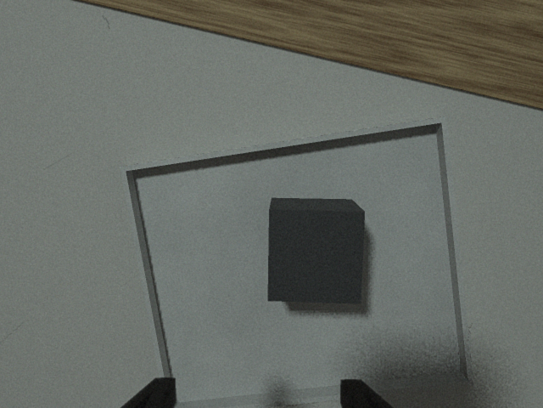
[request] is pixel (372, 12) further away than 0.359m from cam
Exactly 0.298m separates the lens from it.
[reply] No.
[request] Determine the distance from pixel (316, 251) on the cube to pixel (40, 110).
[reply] 0.202m.
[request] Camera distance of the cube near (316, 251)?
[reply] 0.266m.
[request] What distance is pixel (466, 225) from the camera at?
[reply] 0.318m.
